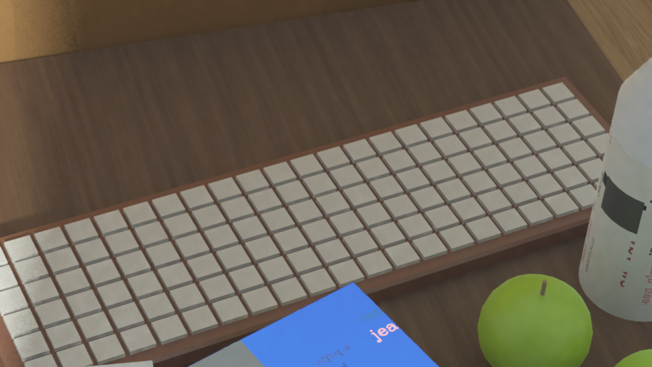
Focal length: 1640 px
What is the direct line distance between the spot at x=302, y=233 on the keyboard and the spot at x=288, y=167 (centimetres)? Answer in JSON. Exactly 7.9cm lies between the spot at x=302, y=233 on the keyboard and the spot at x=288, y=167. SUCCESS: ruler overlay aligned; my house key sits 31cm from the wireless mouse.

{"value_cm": 7.9}

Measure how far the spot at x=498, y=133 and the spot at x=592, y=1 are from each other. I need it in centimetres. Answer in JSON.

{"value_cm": 201}

